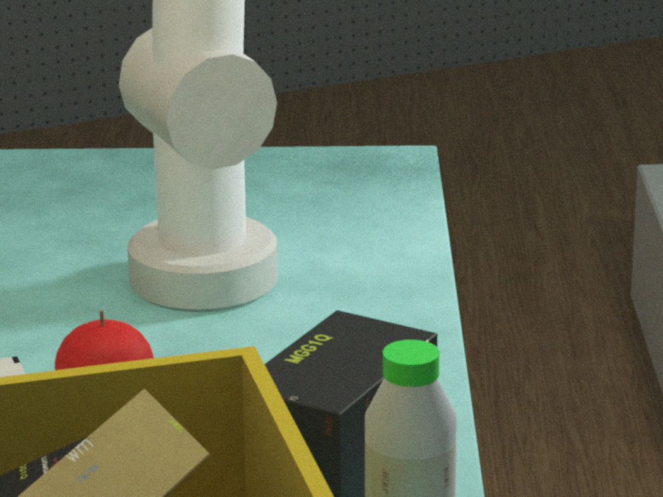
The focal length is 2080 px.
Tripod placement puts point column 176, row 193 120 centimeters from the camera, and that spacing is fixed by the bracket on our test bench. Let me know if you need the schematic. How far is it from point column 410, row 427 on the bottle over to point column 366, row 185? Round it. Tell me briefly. It comes to 49 centimeters.
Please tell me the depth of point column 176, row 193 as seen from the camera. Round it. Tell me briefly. The stated value is 120 centimeters.
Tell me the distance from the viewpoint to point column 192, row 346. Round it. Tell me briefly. That's 117 centimeters.
